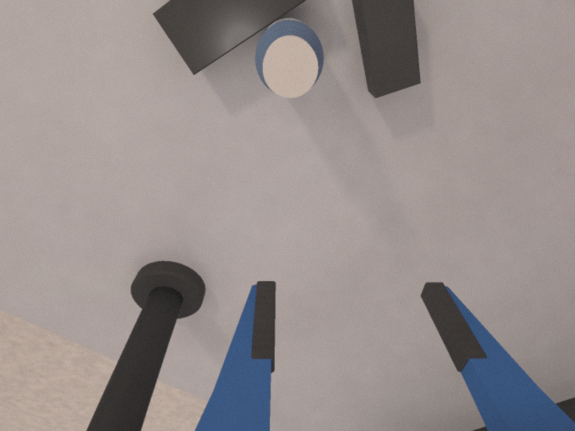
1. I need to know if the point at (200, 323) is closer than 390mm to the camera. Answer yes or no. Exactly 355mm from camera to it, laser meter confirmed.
Yes
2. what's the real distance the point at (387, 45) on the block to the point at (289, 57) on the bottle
83mm
